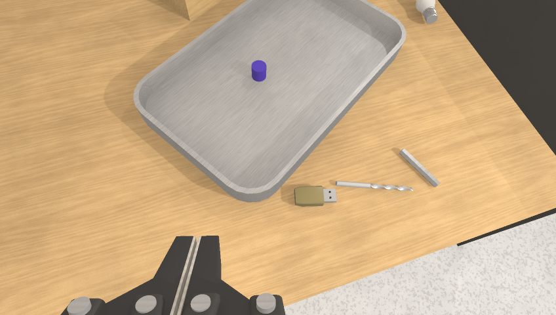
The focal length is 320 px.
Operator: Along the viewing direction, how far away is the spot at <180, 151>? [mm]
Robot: 301
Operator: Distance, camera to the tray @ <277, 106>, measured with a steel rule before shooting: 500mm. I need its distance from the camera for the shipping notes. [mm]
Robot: 500
